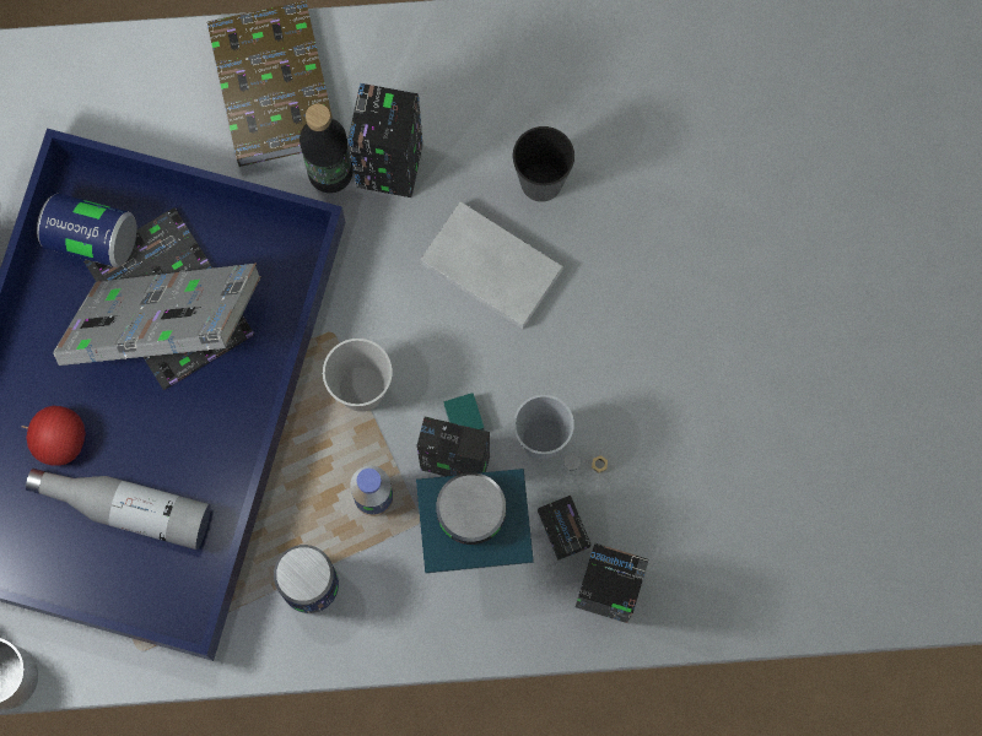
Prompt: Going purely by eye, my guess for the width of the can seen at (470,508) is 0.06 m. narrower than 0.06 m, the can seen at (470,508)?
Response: Nope.

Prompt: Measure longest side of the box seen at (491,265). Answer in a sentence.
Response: The overall length of the box seen at (491,265) works out to 0.16 m.

